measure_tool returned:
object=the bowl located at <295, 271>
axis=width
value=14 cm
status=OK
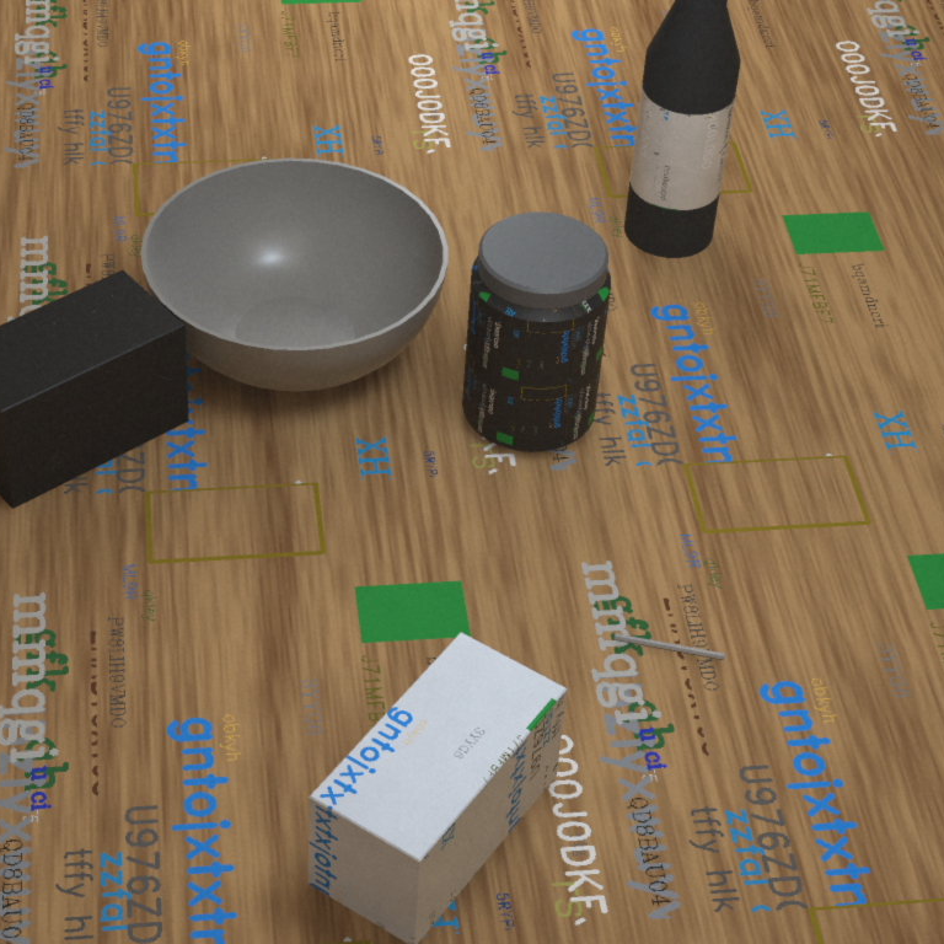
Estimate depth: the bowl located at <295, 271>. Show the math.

True size = 14.0 cm (given)
Edge pixels: (144, 275), (444, 275)
Size in pixels = 444 - 144 = 300 px
Focal length ≈ 2270 px
Depth = focal length · true size / size in pixels = 2270 · 14.0 / 300 = 105.9 cm
